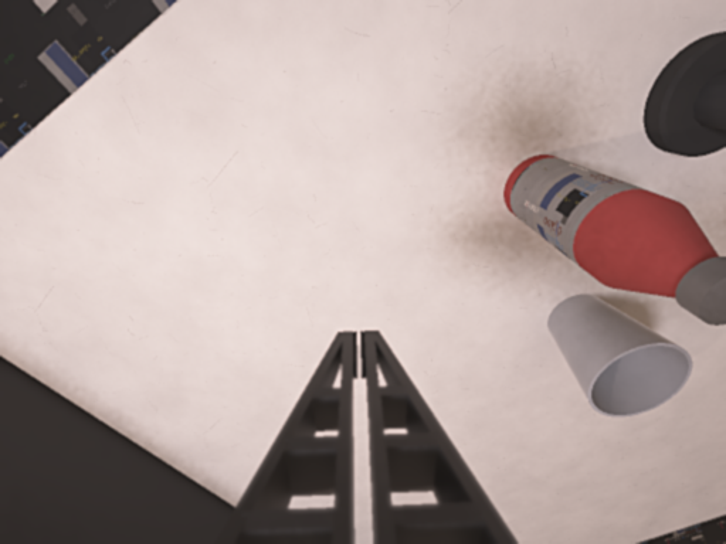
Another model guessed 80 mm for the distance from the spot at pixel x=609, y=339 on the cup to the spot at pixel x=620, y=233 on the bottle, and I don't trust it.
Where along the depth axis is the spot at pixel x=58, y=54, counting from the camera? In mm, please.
950 mm.
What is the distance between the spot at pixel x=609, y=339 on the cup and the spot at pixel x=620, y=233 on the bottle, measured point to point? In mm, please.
The distance is about 160 mm.
